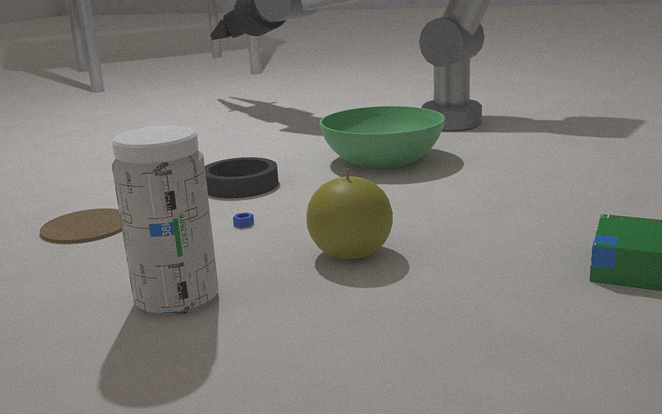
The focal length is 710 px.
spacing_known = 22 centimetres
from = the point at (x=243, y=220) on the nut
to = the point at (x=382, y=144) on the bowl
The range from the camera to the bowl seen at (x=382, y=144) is 87 centimetres.
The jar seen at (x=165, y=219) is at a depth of 54 centimetres.
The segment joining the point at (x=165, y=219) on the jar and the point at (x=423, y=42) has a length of 66 centimetres.
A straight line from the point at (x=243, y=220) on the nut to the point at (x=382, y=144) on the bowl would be 22 centimetres long.
